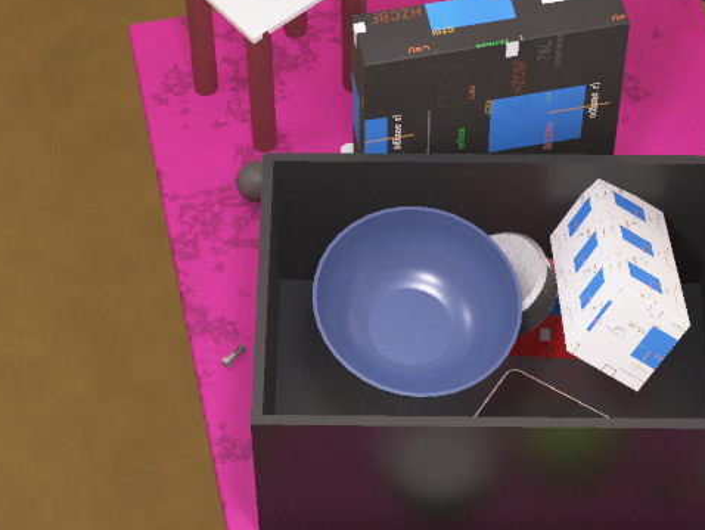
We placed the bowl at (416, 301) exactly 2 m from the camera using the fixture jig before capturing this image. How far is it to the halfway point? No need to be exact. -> 1 m
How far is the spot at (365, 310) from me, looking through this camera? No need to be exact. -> 2 m
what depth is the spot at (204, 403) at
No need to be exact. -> 2.1 m
